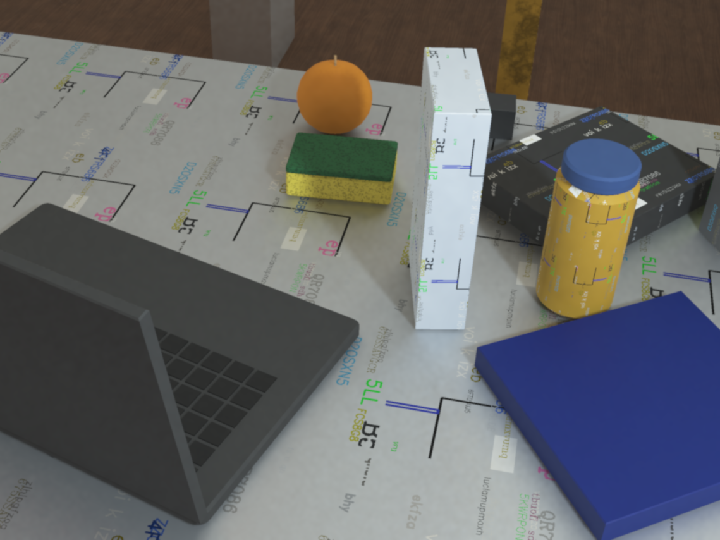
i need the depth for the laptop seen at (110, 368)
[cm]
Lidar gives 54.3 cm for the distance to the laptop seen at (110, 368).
54.3
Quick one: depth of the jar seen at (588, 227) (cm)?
74
